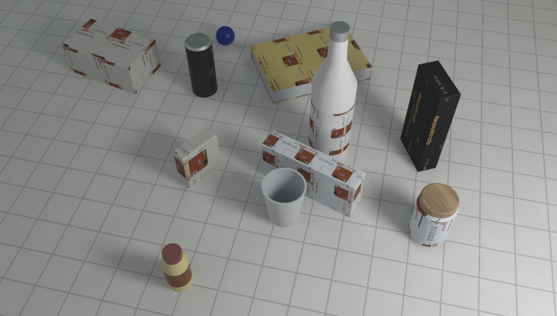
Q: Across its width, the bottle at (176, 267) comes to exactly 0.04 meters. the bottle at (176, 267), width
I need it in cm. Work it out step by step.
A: Real size ≈ 4.0 cm (given)
No estimate is needed, so the answer is 4.0 cm.
